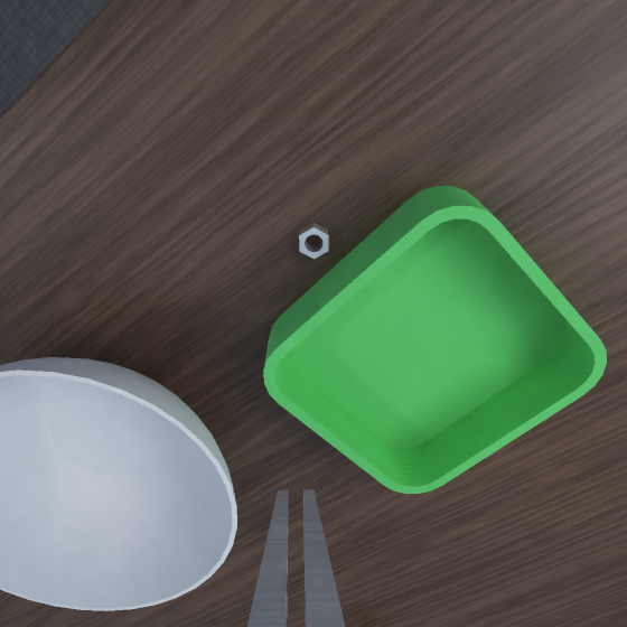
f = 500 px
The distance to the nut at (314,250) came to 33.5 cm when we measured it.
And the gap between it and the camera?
33.5 cm
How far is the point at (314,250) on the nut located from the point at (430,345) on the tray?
approximately 11.5 cm
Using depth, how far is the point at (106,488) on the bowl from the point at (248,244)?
approximately 26.1 cm
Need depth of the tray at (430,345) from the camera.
approximately 37.3 cm
